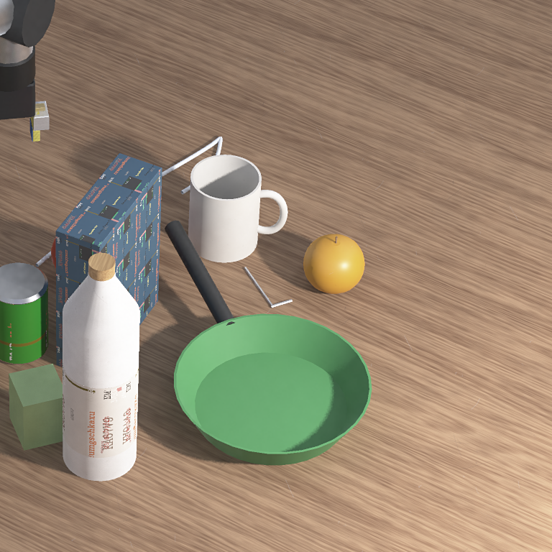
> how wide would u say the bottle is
0.09 meters
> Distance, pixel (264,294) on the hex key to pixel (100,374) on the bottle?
0.42 meters
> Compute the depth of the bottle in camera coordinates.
3 meters
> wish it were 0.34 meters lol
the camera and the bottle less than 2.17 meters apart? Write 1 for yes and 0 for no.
0
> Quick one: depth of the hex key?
3.37 meters
